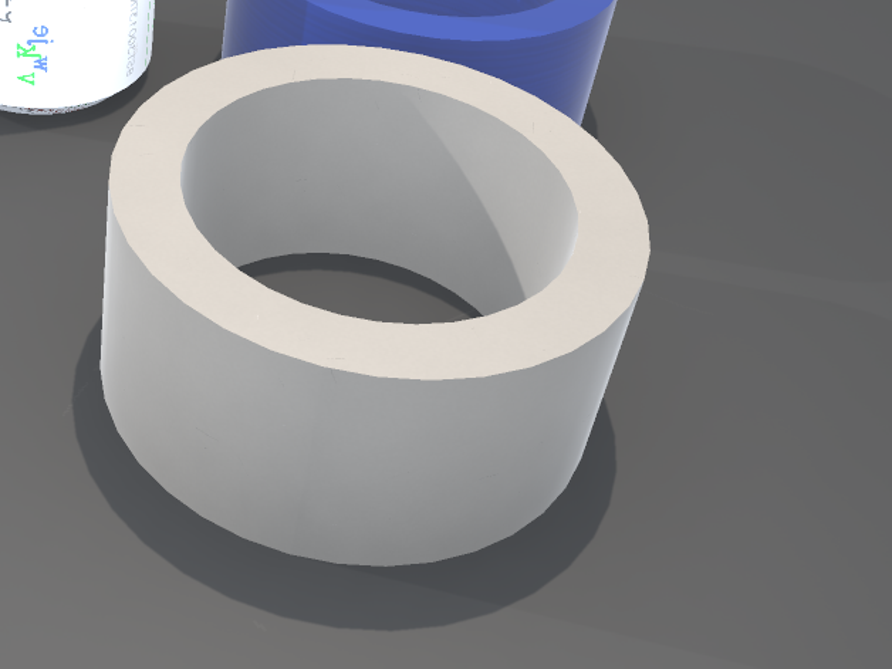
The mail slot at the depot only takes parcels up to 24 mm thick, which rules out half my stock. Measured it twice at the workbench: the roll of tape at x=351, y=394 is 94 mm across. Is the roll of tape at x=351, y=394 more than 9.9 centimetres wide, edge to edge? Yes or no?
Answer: No
